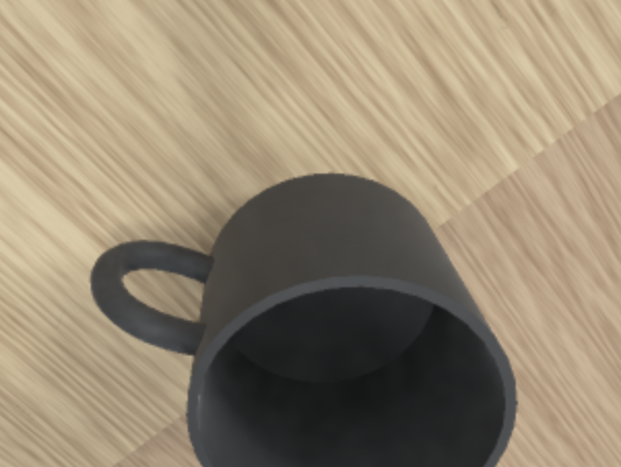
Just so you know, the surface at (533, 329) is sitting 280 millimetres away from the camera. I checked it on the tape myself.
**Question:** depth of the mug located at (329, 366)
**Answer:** about 275 millimetres

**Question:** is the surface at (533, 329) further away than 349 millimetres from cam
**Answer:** no

